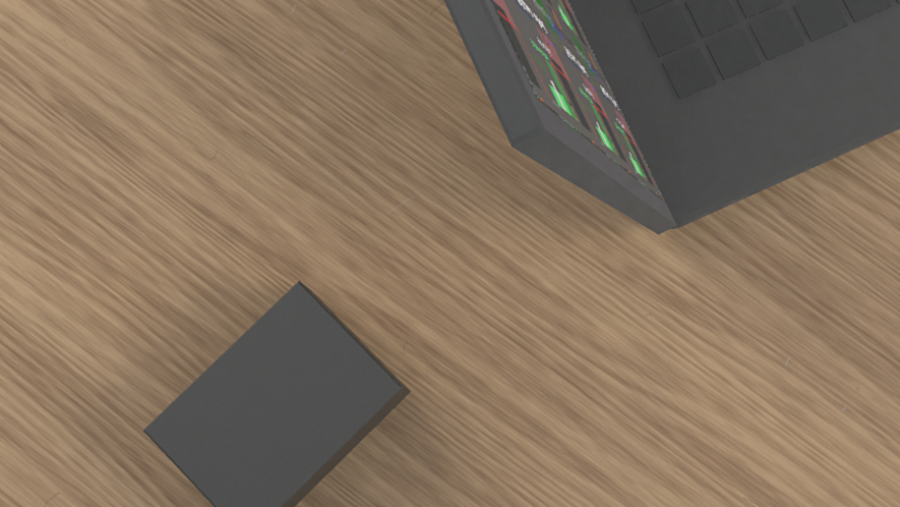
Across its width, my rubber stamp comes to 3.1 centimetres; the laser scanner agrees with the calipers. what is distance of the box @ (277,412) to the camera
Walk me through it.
Real size: about 7.8 cm
Edge pixels: (197, 489), (356, 336)
Apparent size = sqrt((356 - 197)^2 + (489 - 336)^2) = 221 px
Focal length: about 1200 px
Distance = focal length * real size / apparent size = 1200 * 7.8 / 221 = 42.4 cm
